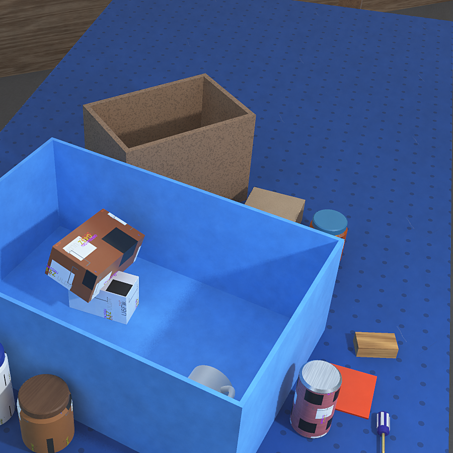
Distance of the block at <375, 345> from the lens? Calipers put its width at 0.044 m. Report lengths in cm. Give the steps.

Actual span ~ 4.4 cm (as stated)
Edges: (375, 357), (376, 332)
Span in the image = sqrt((376 - 375)**2 + (357 - 332)**2) = 25 px
Focal length ~ 770 px
Depth = focal length * actual span / span in the image = 770 * 4.4 / 25 = 135.5 cm
